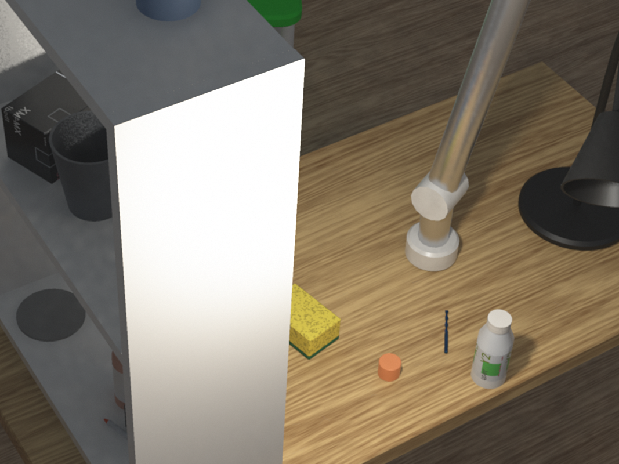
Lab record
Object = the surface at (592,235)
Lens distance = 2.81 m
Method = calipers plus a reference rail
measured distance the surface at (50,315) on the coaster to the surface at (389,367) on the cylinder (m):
0.61
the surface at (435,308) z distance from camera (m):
2.69
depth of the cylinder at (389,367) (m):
2.54
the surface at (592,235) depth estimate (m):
2.81
